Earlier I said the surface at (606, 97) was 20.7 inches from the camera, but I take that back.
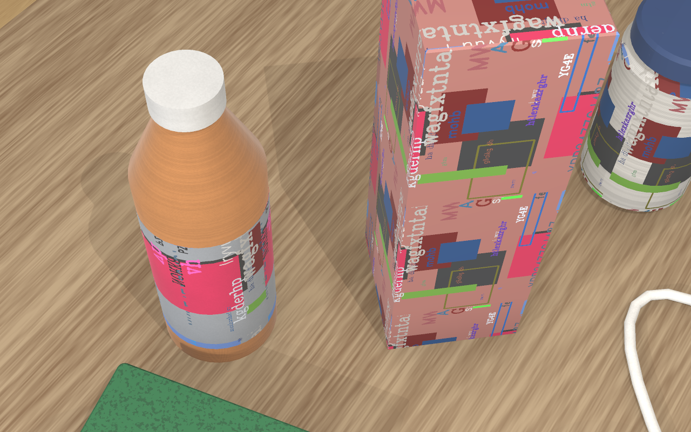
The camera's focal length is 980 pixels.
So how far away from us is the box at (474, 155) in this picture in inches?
around 14.6 inches
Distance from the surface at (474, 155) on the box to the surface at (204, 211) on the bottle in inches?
around 4.3 inches
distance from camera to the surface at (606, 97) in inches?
around 20.1 inches
